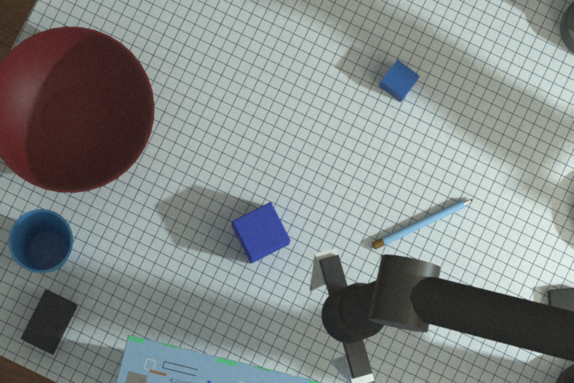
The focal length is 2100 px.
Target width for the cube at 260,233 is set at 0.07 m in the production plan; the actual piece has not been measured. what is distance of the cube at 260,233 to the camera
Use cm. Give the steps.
Real span ≈ 5.3 cm
Endpoints: (240, 242), (281, 222)
Span in the image = √((281 - 240)² + (242 - 222)²) = 46 px
Distance = focal length × real span / span in the image = 2100 × 5.3 / 46 = 242.0 cm
